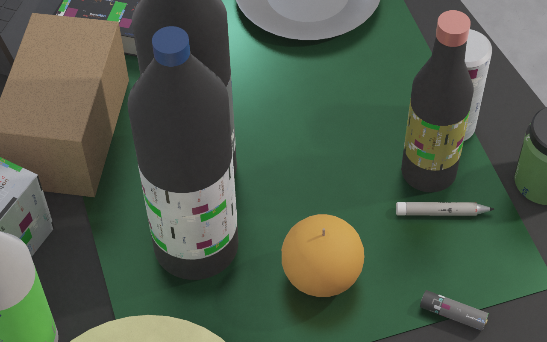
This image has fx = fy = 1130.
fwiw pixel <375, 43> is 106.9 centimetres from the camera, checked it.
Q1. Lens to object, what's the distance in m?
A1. 1.069 m

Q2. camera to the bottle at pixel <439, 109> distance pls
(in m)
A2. 0.879 m

